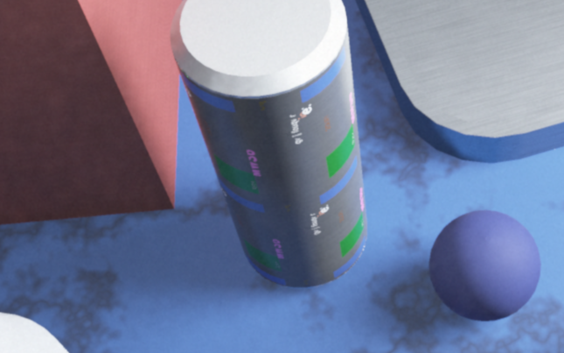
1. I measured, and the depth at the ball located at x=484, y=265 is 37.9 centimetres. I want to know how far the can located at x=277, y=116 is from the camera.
Roughly 31.8 centimetres.
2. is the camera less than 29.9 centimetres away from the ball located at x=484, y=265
No.
